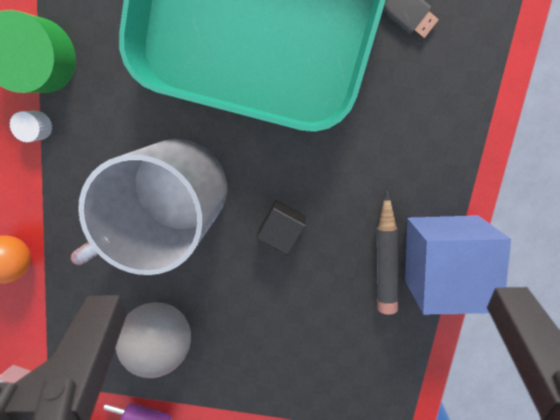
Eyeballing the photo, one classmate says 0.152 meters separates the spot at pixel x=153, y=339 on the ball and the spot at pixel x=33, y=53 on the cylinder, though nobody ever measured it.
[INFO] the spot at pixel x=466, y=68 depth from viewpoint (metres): 0.292
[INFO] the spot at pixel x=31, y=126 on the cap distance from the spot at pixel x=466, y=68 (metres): 0.312
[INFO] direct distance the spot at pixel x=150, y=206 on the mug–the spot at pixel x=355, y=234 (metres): 0.161
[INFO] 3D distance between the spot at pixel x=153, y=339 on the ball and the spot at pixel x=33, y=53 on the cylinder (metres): 0.212
